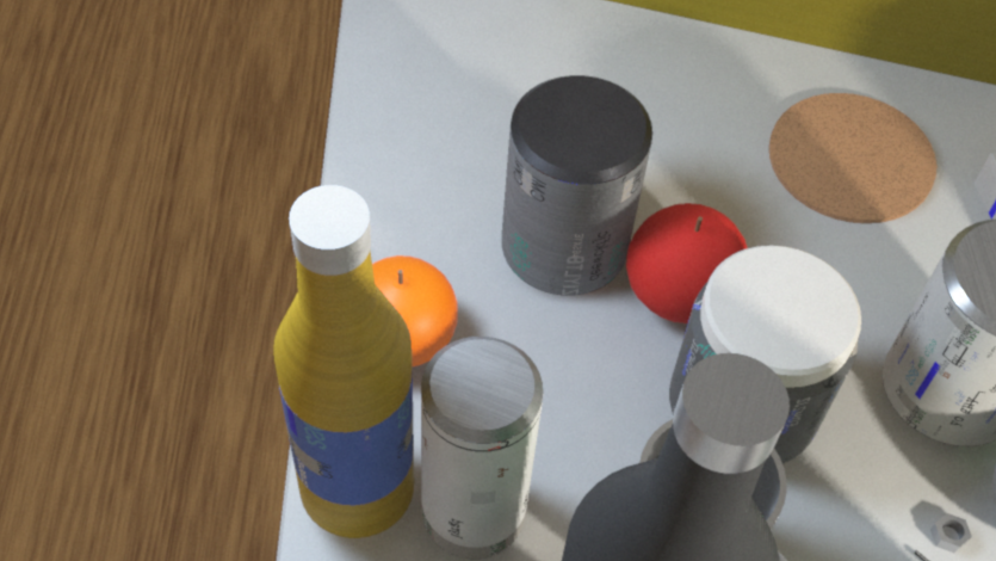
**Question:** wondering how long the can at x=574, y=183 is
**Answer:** ~123 millimeters

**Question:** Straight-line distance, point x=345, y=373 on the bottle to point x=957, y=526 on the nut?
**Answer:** ~339 millimeters

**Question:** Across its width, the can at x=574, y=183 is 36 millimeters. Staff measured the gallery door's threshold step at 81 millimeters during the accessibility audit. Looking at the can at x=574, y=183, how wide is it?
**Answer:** 36 millimeters

